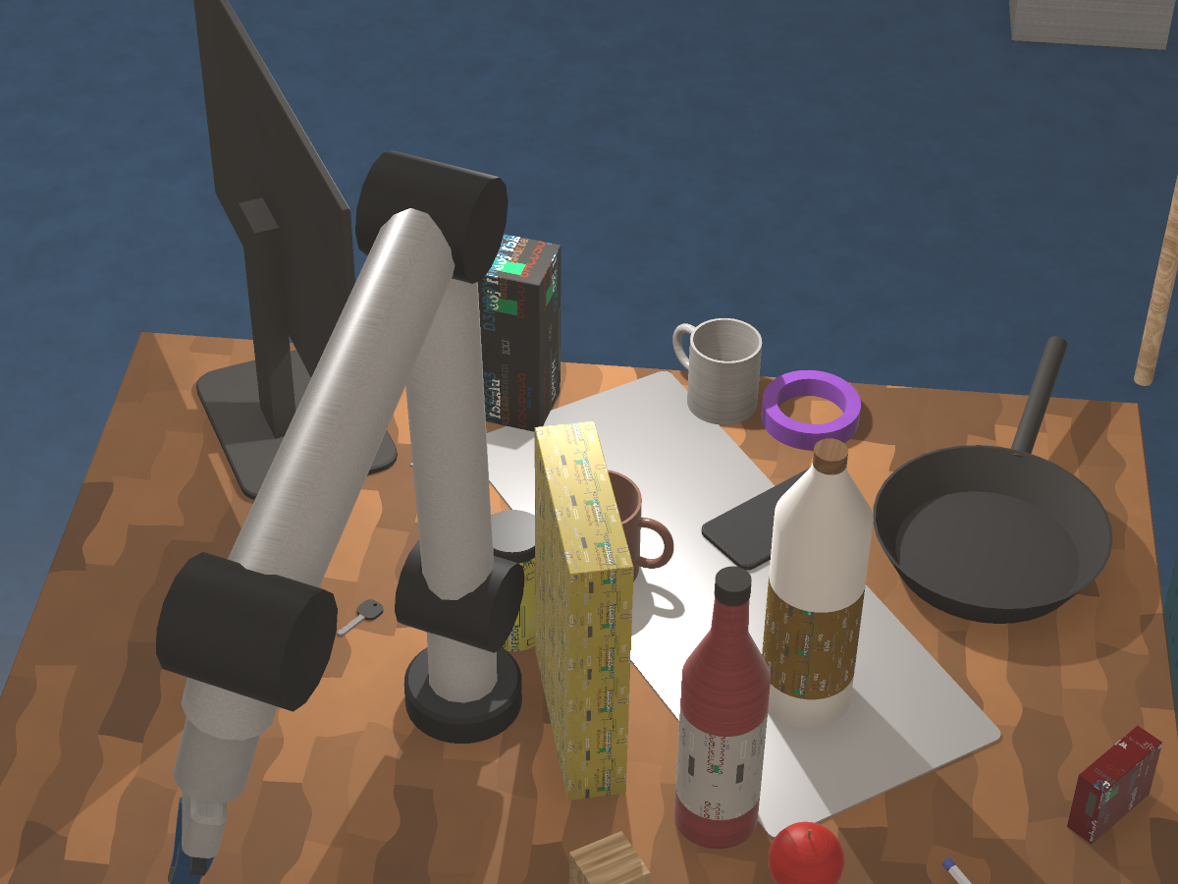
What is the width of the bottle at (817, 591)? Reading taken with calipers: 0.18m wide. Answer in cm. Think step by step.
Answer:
True size ≈ 18.0 cm (given)
No estimate is needed, so the answer is 18.0 cm.
